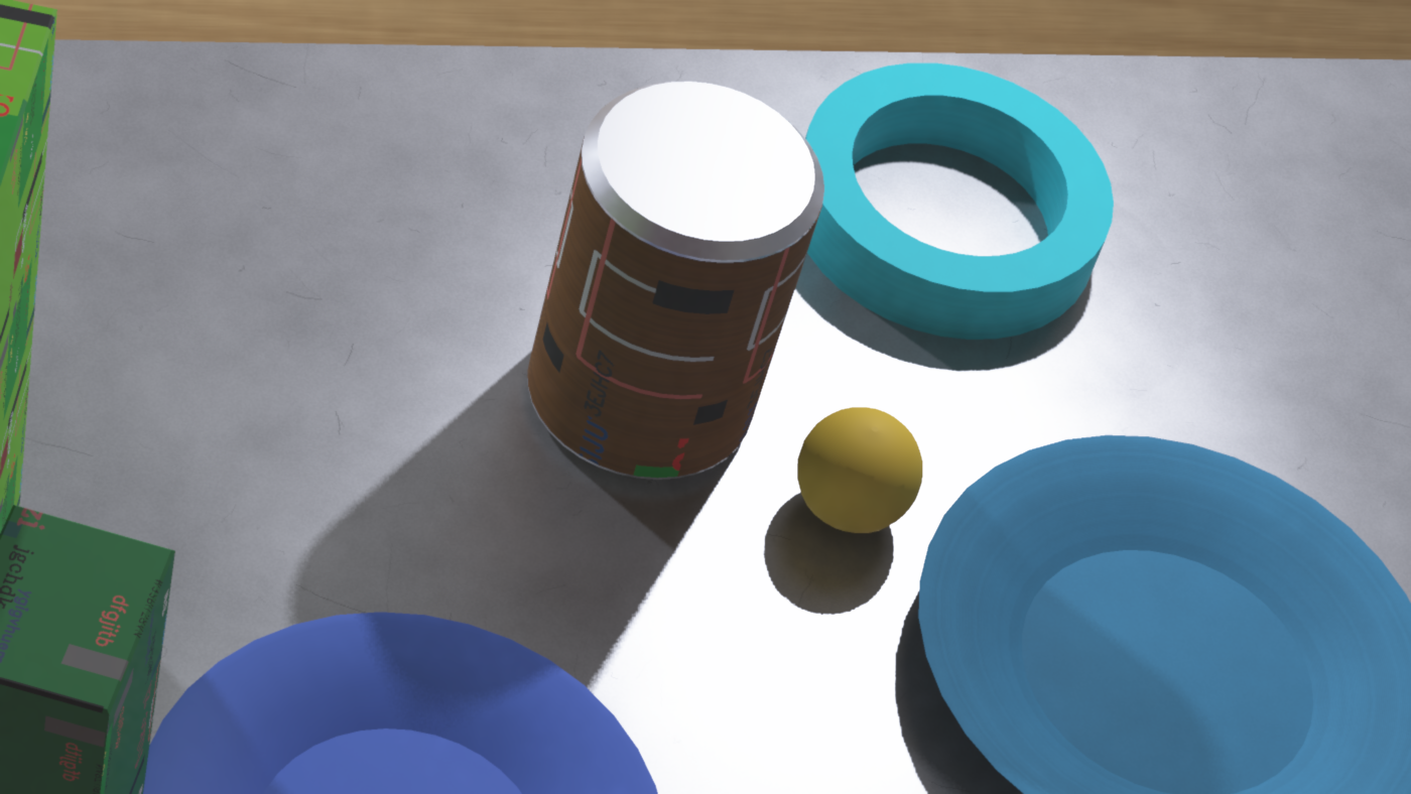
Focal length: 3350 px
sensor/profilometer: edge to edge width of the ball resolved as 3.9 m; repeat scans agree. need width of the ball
Roughly 3.9 cm. The 3.9 m figure must have the wrong number or unit.
